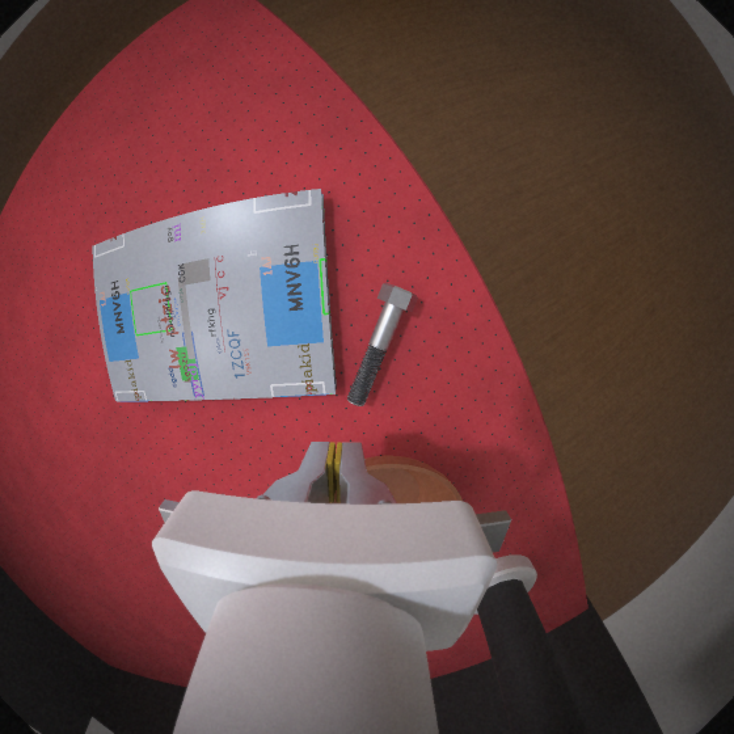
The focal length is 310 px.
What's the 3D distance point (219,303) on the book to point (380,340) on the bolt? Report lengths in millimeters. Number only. 98
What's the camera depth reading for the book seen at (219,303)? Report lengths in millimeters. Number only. 165
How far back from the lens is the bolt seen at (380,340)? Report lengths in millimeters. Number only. 170
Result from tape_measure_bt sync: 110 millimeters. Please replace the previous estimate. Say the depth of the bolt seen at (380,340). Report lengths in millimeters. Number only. 110
